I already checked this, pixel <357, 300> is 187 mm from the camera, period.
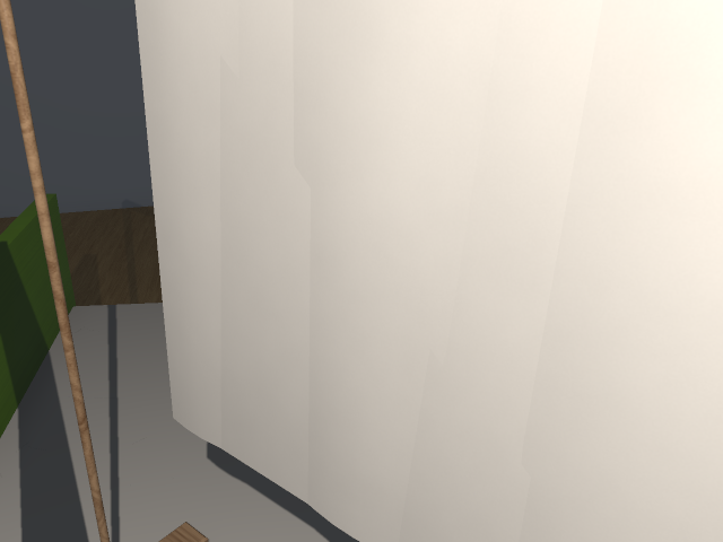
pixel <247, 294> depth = 220 mm
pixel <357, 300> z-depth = 187 mm
